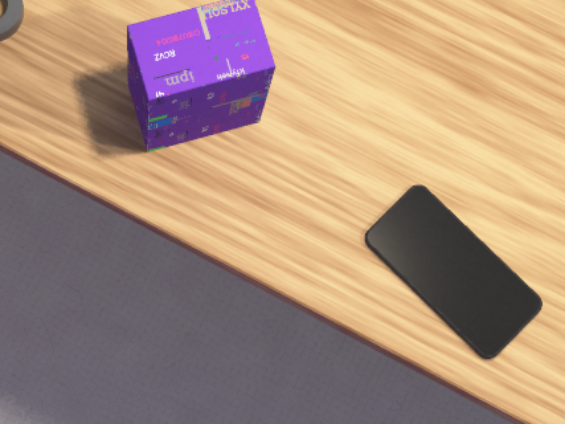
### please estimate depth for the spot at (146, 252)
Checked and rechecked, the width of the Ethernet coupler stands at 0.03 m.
2.2 m

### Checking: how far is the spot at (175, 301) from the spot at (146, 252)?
0.08 m

